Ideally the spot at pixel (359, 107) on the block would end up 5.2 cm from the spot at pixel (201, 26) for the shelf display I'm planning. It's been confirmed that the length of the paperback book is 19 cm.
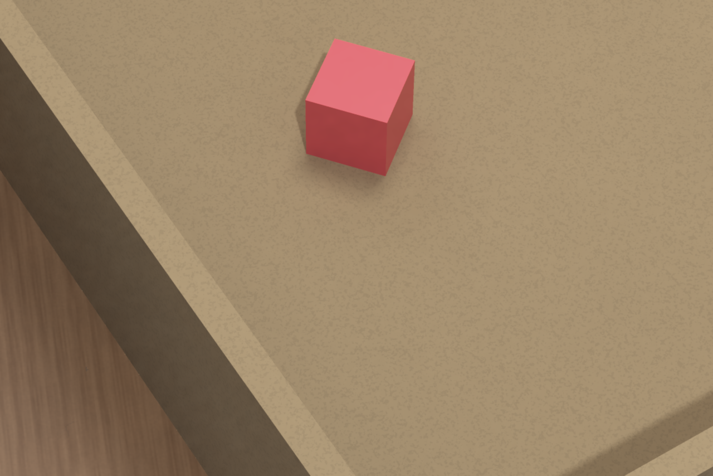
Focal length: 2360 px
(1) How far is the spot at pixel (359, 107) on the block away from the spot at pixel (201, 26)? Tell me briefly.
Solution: Around 7.2 cm.
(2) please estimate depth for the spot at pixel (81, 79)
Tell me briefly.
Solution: Roughly 68.7 cm.
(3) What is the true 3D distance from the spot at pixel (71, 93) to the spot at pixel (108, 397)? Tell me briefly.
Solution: ~8.6 cm
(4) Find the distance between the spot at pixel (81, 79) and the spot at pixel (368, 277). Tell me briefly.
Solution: ~10.9 cm
